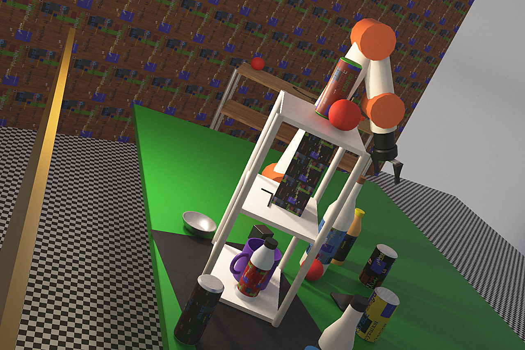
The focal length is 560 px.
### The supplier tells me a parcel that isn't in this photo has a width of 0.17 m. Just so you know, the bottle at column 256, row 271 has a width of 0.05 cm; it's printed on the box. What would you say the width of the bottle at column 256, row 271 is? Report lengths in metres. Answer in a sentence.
That 0.05 cm doesn't fit this picture. I'd estimate 0.05 m.

